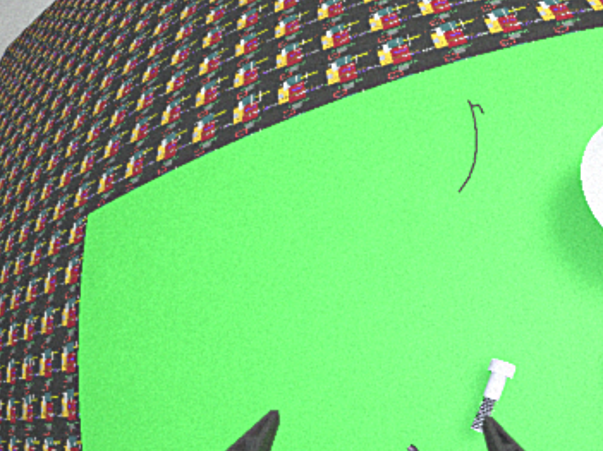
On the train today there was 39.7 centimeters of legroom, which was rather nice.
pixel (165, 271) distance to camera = 60 centimeters.
